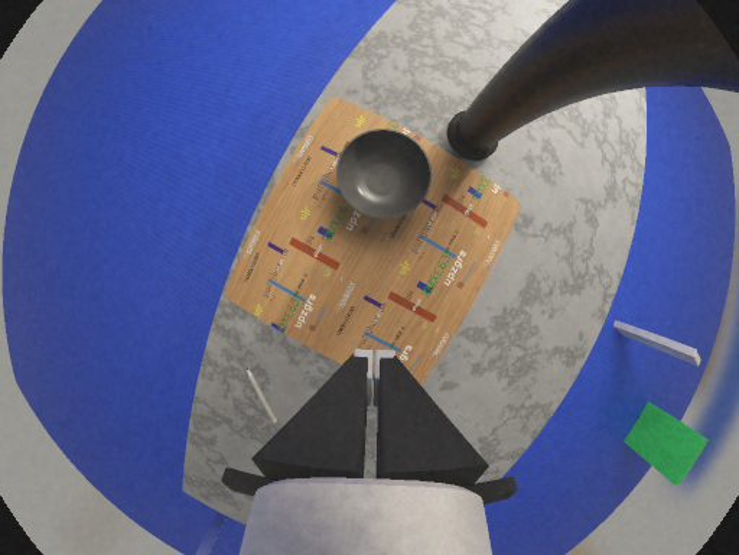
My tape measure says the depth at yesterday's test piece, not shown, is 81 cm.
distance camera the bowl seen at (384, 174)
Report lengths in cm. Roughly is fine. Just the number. 39
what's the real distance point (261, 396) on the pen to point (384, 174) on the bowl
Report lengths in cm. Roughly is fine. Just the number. 44
